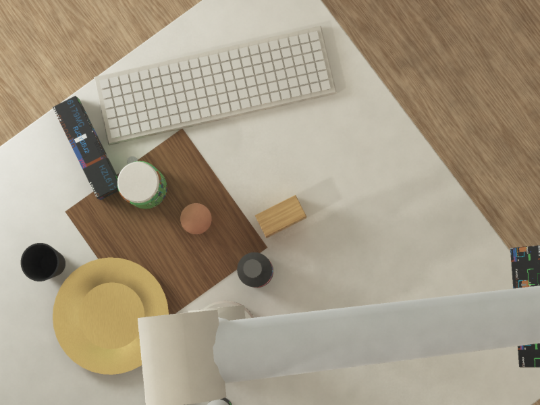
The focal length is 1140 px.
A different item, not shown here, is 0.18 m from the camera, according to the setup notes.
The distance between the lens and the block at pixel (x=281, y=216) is 2.05 m.
